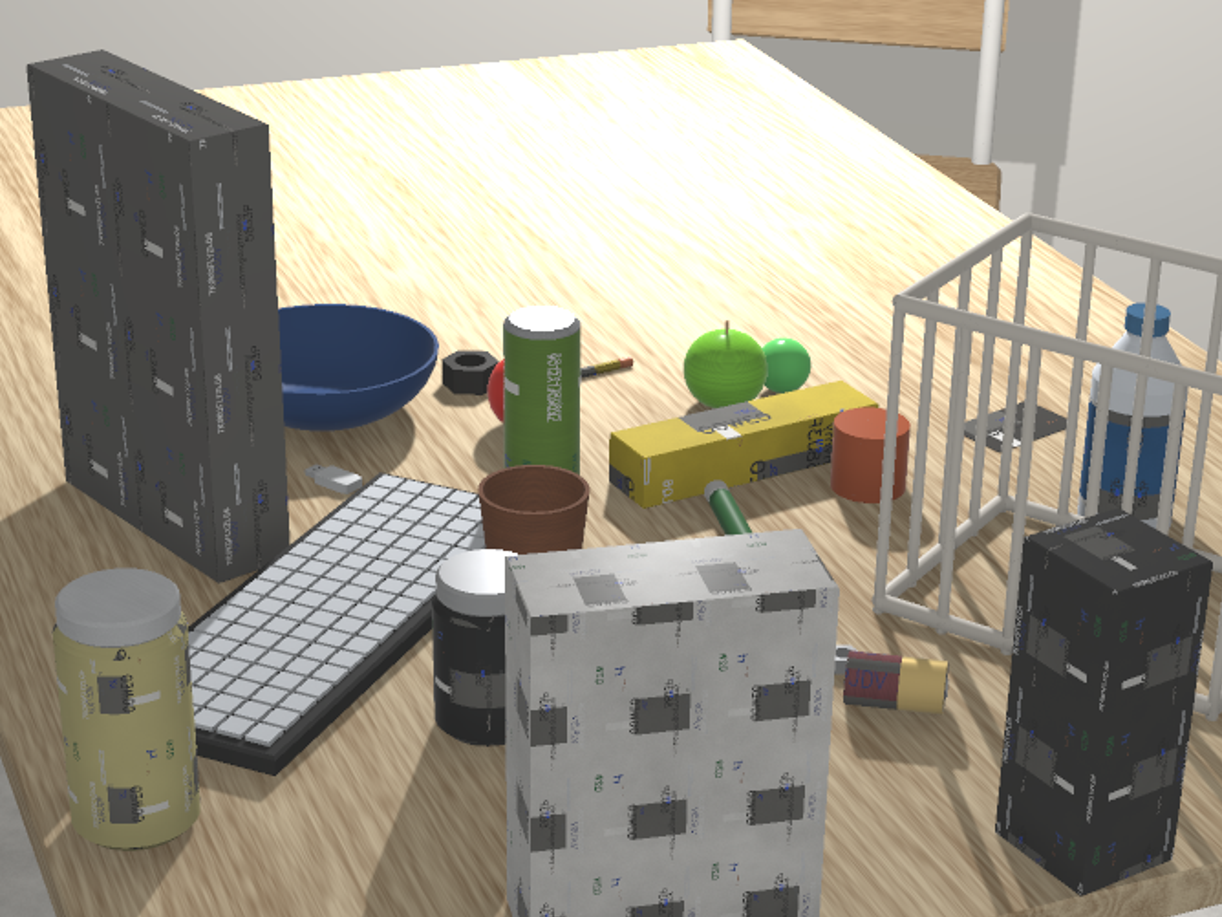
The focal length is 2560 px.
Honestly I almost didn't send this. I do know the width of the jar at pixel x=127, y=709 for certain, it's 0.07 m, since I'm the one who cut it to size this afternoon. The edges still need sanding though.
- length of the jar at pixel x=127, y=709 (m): 0.15
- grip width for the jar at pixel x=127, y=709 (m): 0.07
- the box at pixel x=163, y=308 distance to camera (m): 1.63
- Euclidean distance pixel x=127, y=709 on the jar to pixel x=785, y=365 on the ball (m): 0.74
